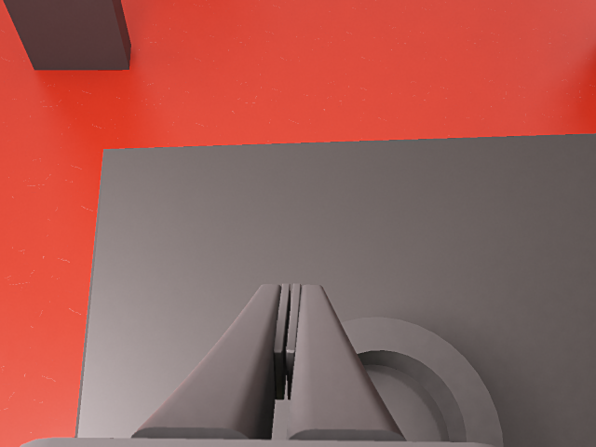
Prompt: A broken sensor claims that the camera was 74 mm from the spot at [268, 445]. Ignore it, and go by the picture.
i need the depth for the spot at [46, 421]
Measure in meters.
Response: 1.03 meters

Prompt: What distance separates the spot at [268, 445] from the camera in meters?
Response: 0.087 meters

